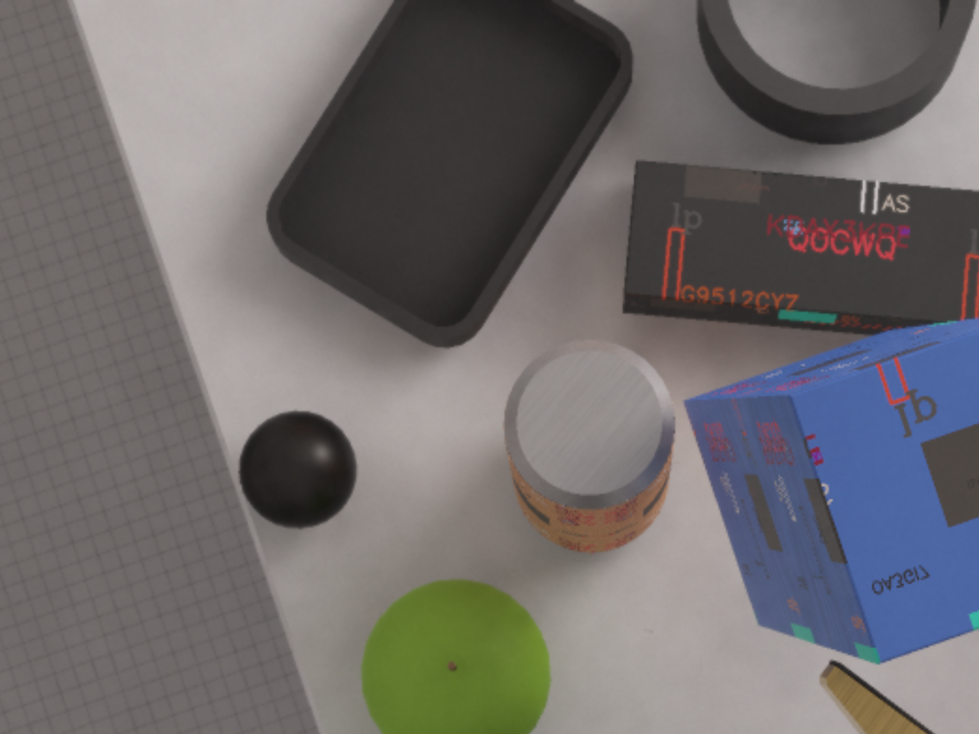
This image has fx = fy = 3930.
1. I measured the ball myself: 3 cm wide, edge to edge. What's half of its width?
1.5 cm
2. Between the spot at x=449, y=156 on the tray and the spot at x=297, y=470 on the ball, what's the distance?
10 cm
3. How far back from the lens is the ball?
100.9 cm
